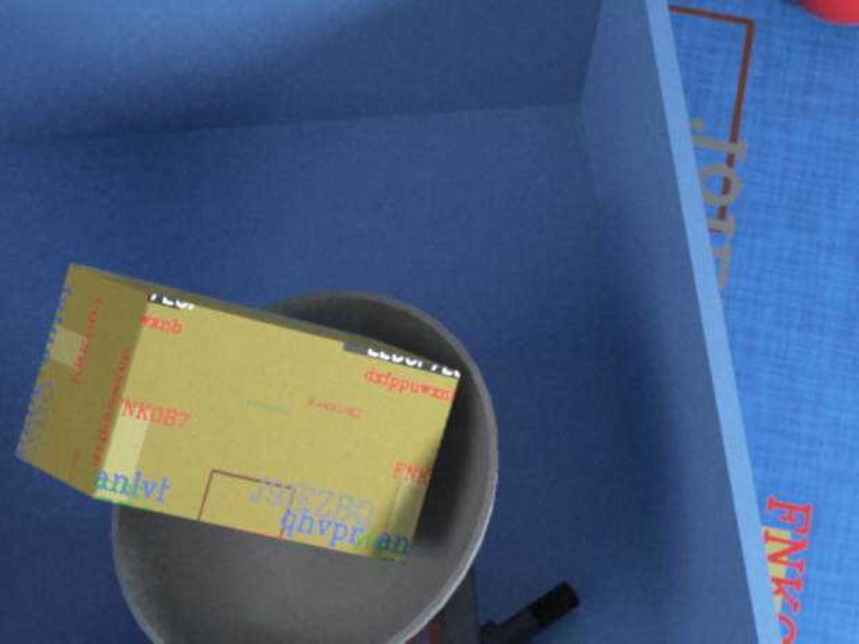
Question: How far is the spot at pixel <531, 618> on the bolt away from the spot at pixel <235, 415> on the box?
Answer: About 217mm.

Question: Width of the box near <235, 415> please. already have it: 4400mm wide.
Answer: It looks closer to 75mm, so I'd double-check that 4400mm.

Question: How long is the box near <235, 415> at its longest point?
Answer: About 145mm.

